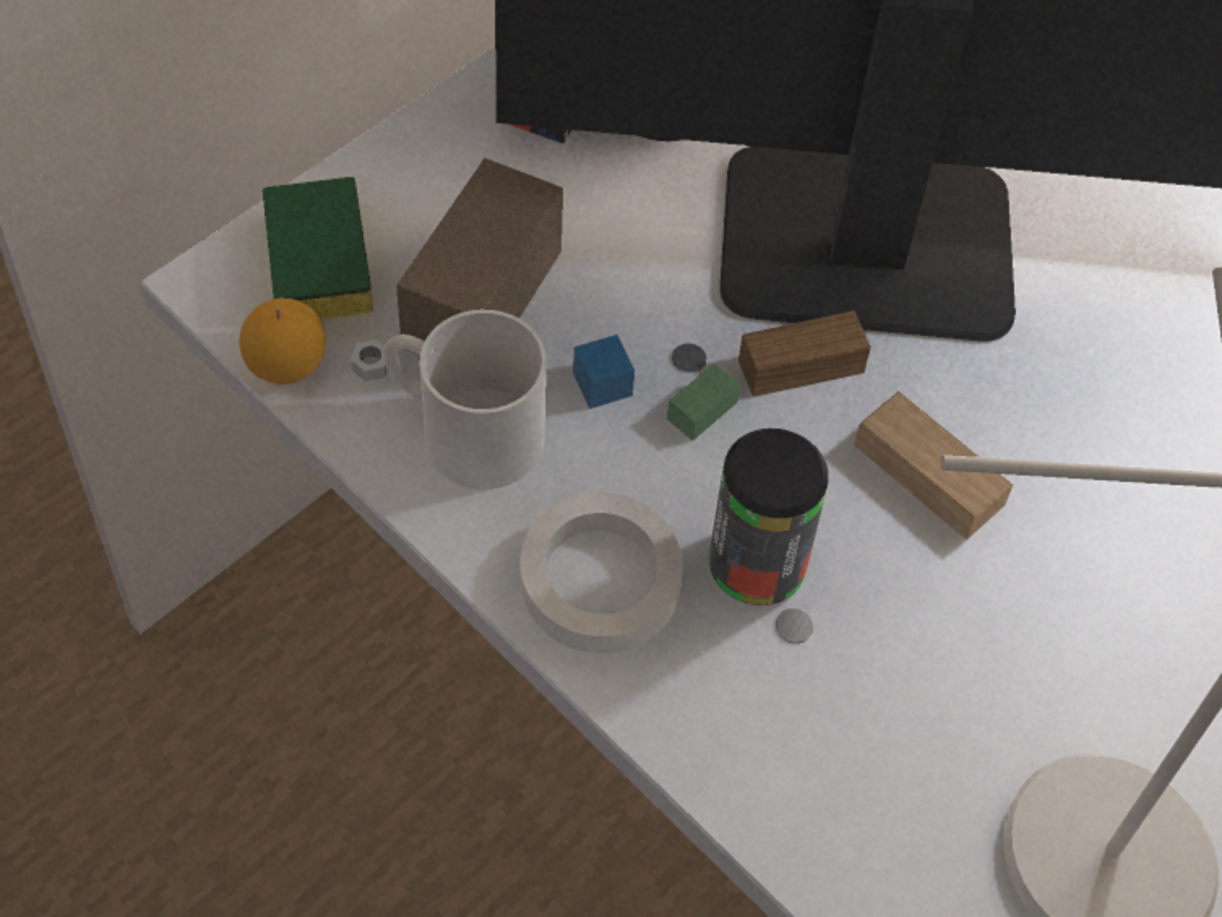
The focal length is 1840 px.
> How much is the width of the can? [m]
0.064
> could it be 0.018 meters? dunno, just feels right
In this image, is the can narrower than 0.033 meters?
No.
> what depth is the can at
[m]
1.139
